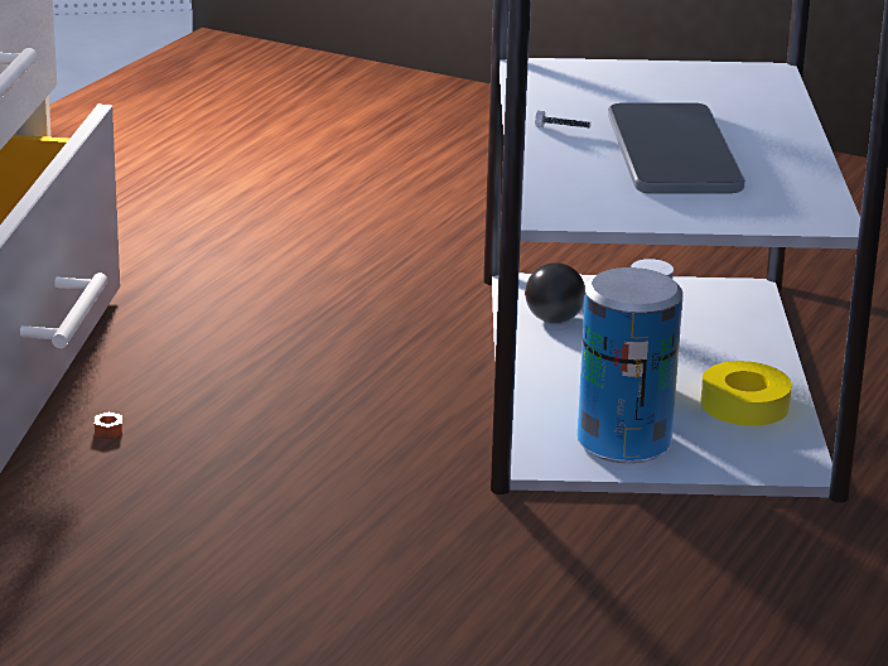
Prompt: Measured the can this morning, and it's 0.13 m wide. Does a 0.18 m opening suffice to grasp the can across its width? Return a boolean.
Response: True

